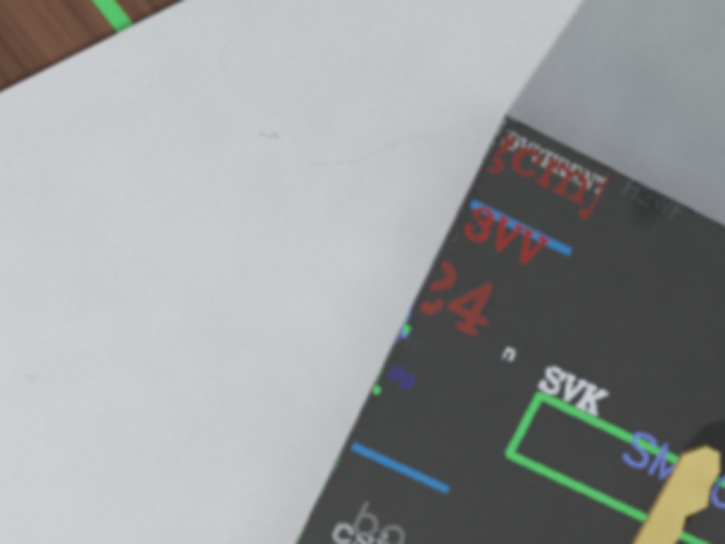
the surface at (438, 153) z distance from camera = 22.3 centimetres
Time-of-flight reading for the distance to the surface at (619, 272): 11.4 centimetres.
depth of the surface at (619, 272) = 11.4 centimetres
